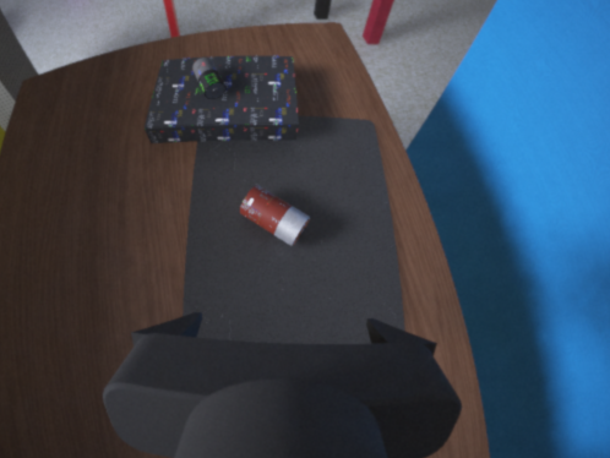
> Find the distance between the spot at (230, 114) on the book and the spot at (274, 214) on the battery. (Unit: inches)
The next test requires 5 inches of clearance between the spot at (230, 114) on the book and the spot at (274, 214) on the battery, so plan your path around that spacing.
I'd say 5.2 inches.
